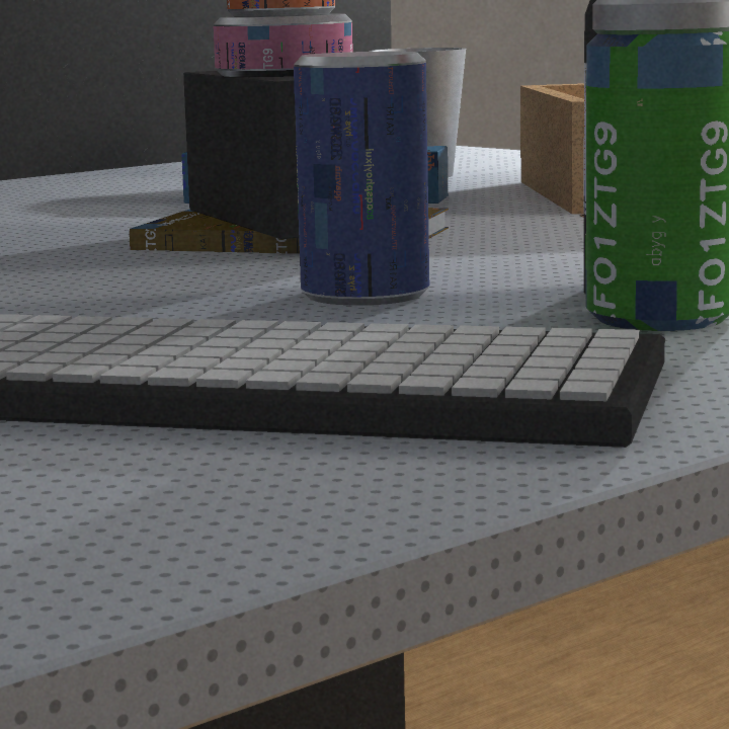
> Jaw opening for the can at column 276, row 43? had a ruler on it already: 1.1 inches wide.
1.1 inches
